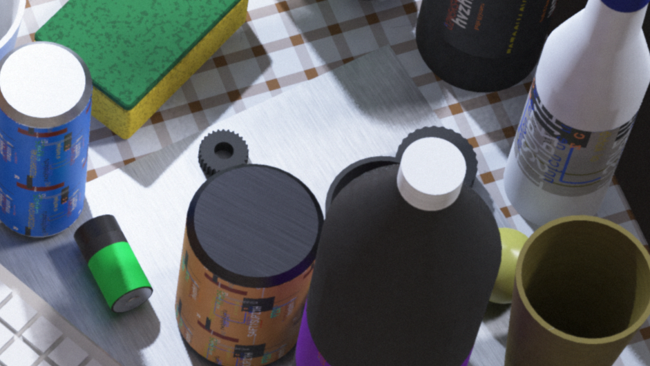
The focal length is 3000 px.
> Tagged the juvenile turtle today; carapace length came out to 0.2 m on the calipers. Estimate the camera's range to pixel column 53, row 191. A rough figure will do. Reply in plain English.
Depth: 1.6 m.
